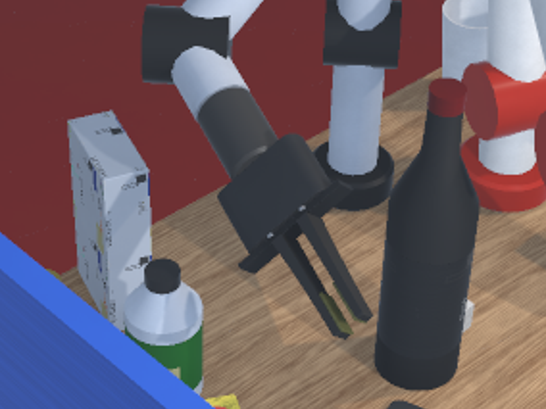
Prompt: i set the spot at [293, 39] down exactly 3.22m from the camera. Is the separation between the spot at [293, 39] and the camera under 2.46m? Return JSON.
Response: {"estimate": false}

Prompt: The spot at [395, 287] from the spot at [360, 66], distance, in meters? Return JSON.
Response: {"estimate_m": 0.26}

